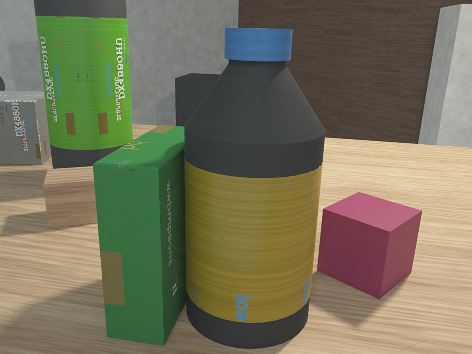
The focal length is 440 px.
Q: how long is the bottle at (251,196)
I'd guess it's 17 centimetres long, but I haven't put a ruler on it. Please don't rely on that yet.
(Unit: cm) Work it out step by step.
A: Distance ≈ 19.5 cm
Edge pixels: (248, 348), (257, 28)
Span in the image = sqrt((257 - 248)^2 + (348 - 28)^2) = 320 px
Real span = distance * span in the image / focal length = 19.5 * 320 / 440 = 14.2 cm
